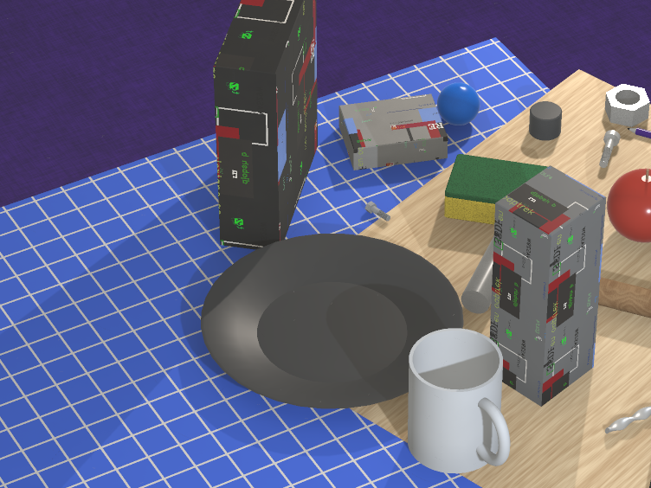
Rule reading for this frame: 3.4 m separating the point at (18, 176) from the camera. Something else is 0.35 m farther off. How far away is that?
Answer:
3.75 m.
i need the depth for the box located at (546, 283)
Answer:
Approximately 2.01 m.
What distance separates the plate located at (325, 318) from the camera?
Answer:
Approximately 2.16 m.
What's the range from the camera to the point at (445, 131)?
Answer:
Approximately 2.31 m.
